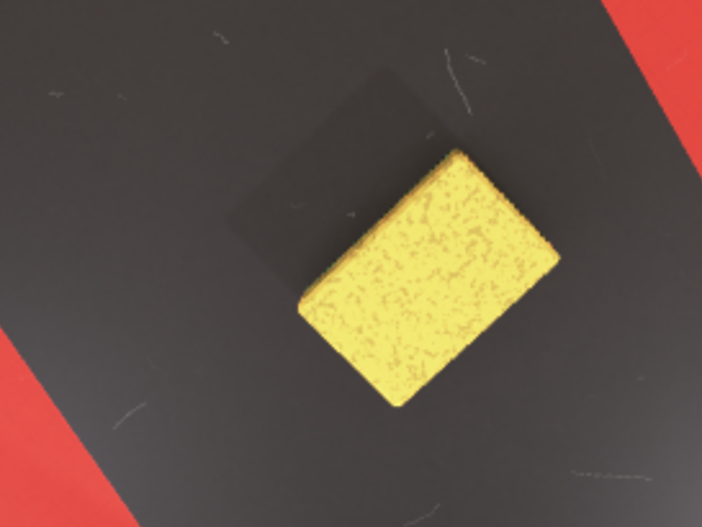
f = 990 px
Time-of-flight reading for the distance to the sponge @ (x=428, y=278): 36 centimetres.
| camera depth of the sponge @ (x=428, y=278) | 36 centimetres. |
